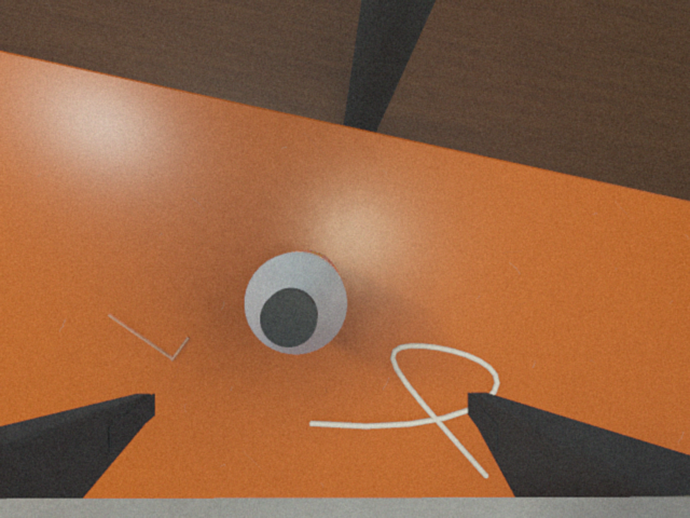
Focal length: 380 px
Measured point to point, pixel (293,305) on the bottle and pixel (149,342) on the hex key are 23 cm apart.
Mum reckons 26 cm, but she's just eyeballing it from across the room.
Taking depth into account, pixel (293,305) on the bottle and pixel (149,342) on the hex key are 23 cm apart.
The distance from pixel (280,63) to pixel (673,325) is 101 cm.
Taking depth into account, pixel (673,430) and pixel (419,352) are 27 cm apart.
